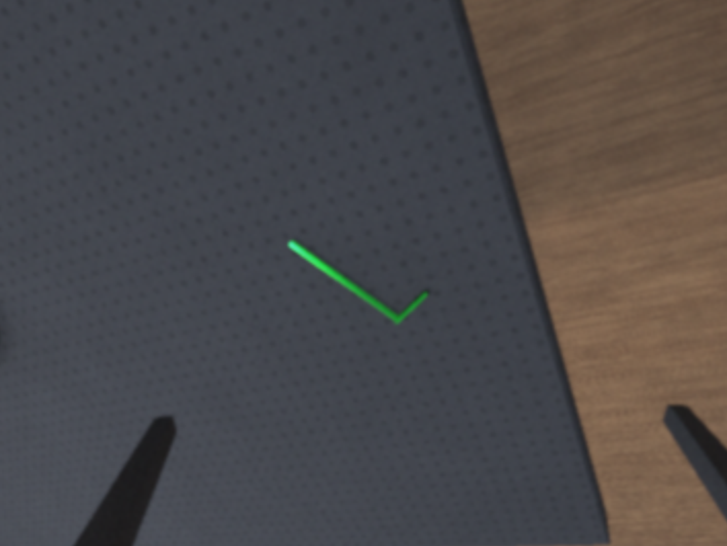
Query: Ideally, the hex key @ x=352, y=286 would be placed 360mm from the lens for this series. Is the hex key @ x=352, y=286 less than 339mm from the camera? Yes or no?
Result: Yes
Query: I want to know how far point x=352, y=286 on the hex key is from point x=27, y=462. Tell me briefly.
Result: Looks like 375mm.
